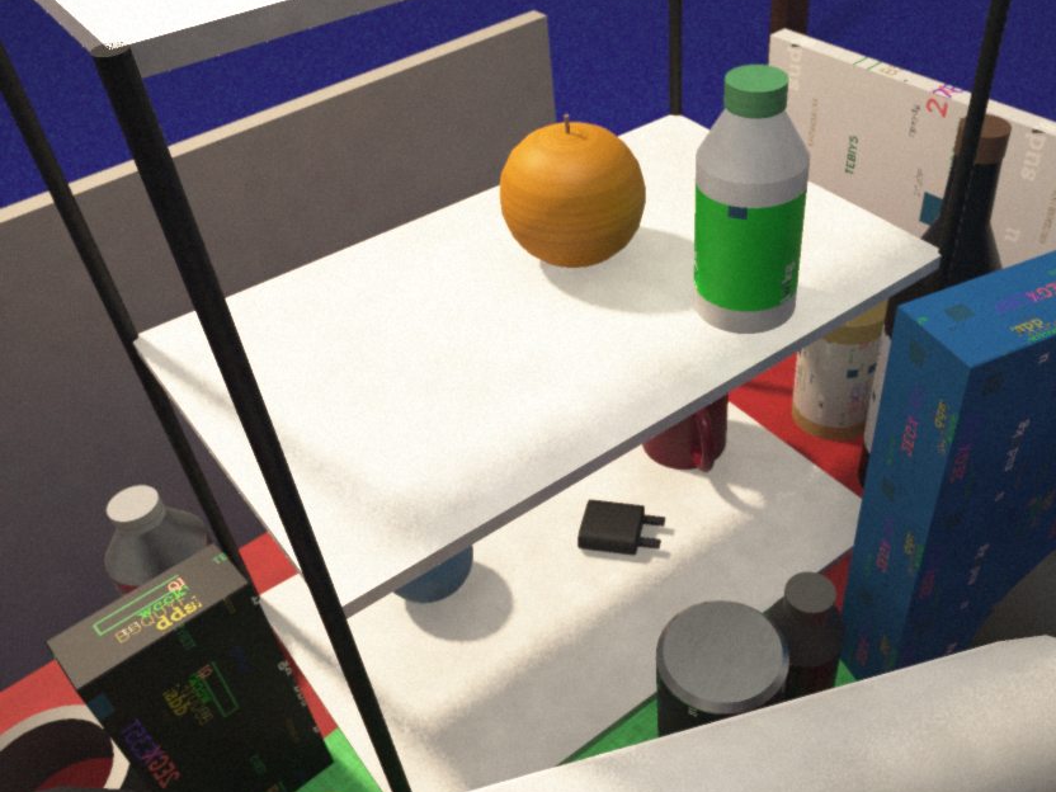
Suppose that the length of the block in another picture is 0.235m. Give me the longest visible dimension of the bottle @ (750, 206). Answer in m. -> 0.136m
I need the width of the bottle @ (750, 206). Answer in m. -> 0.055m
